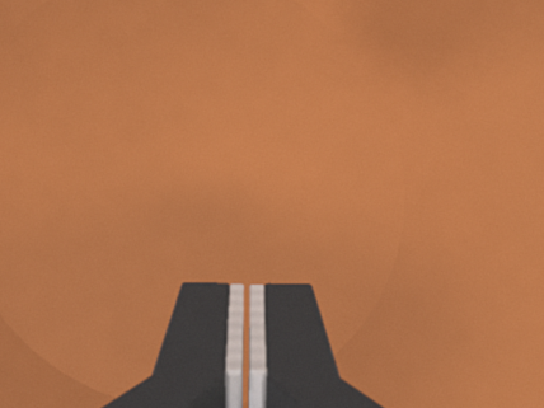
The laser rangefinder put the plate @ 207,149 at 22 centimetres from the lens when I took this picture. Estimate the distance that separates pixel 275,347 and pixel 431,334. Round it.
11 centimetres
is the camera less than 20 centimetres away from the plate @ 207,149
no
